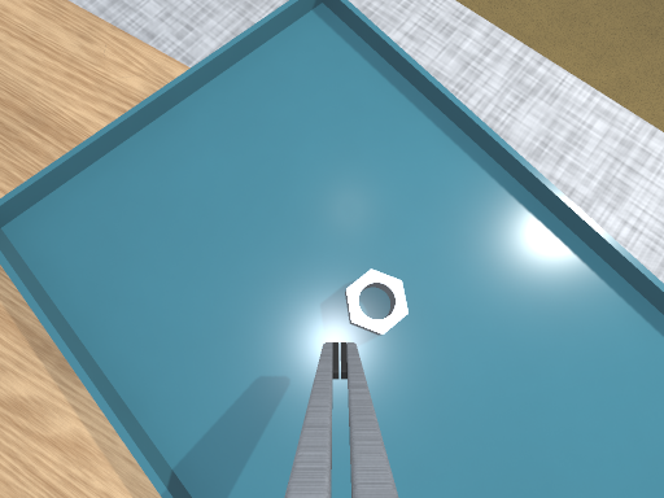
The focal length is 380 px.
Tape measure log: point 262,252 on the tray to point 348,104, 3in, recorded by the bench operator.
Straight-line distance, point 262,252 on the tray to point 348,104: 3in.
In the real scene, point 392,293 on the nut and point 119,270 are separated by 4.2in, point to point.
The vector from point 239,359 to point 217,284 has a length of 1.2in.
